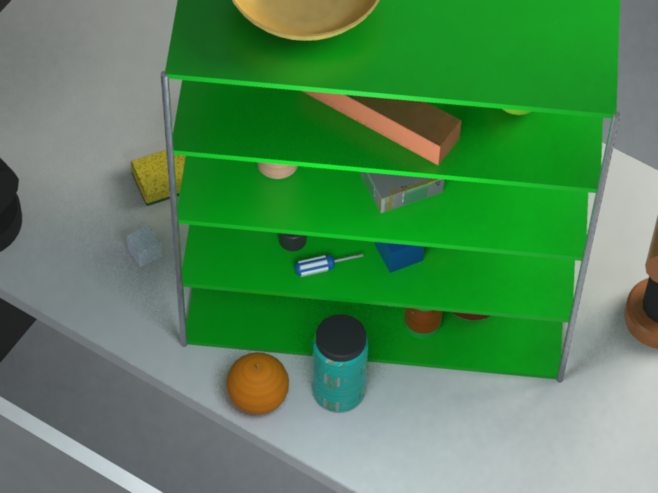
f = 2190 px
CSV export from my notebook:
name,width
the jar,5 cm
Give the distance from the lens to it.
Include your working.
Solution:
True size: about 5.0 cm (as stated)
Endpoints: (312, 361), (366, 363)
Size in the image = sqrt((366 - 312)^2 + (363 - 361)^2) = 54 px
Depth = focal length * true size / size in the image = 2190 * 5.0 / 54 = 202.8 cm
